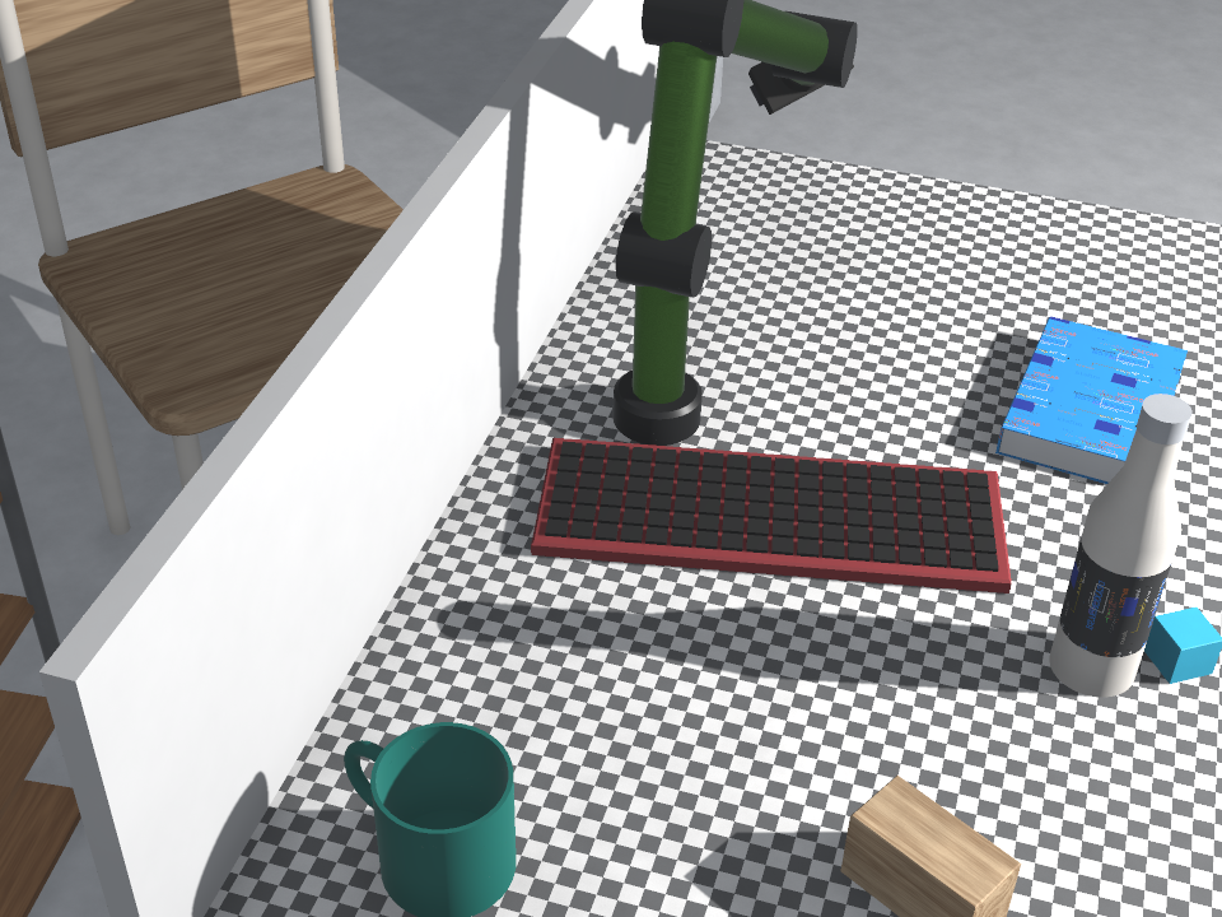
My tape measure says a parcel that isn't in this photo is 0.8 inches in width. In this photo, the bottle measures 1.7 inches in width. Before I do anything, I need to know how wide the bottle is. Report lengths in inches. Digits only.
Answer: 1.7
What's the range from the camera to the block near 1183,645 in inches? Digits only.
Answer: 33
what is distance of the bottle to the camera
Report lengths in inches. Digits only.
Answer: 31
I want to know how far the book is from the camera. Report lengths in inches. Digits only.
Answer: 39.6
